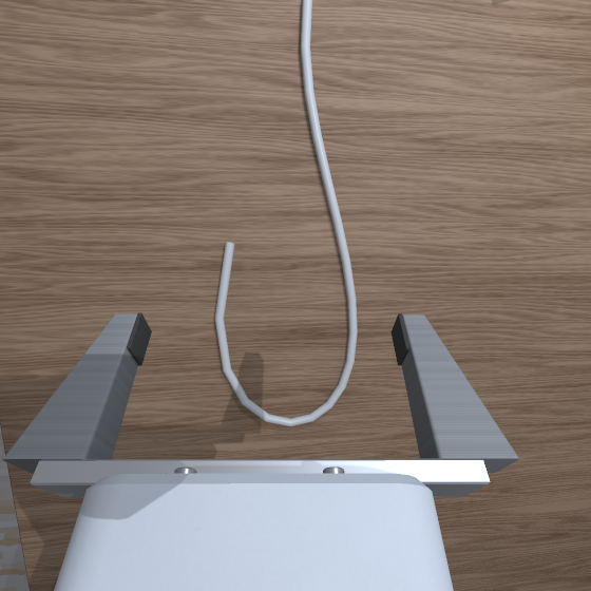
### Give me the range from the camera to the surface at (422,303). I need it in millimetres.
302 mm

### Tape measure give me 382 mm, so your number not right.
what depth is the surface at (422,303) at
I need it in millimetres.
382 mm

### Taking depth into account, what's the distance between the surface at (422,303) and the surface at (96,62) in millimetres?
371 mm

